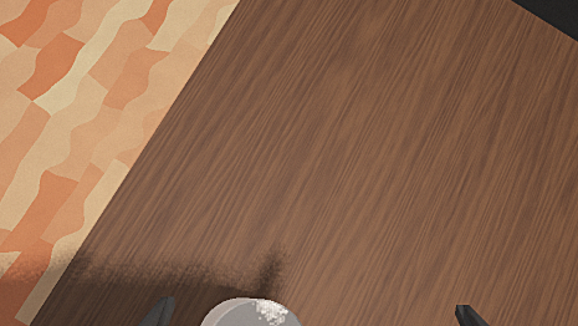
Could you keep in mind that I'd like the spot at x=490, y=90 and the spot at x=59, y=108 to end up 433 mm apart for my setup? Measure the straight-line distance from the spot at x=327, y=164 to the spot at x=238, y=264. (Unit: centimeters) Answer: 10 cm.
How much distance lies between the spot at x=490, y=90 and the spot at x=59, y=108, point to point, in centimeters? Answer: 34.1 cm.
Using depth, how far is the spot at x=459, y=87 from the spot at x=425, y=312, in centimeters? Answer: 18.5 cm.
